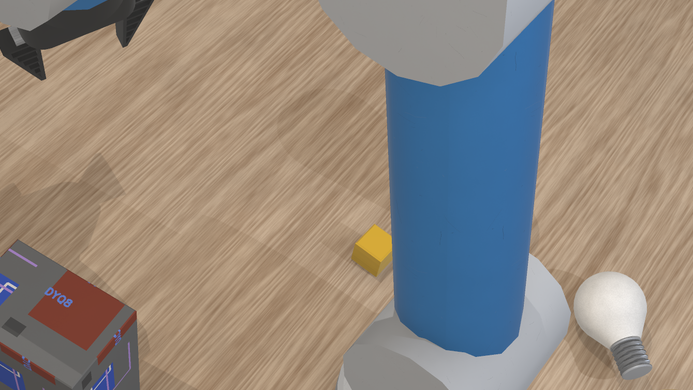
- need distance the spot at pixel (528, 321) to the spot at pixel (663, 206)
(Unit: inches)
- 13.3 in
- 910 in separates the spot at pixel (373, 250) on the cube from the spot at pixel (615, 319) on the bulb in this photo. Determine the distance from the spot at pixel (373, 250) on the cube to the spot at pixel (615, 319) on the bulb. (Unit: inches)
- Roughly 7.9 in. The 910 in figure must have the wrong number or unit.
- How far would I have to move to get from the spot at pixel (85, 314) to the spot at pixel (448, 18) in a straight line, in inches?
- 12.5 in
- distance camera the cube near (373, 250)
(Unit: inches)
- 34.5 in
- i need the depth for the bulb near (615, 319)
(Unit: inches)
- 33.3 in
